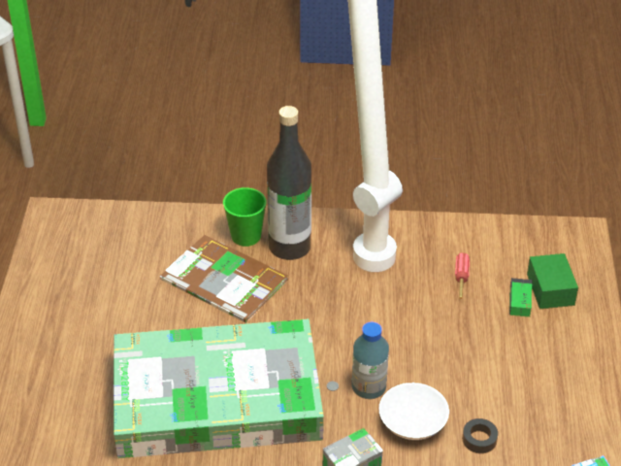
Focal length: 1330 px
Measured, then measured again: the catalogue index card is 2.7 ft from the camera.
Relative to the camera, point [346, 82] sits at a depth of 13.5 ft.
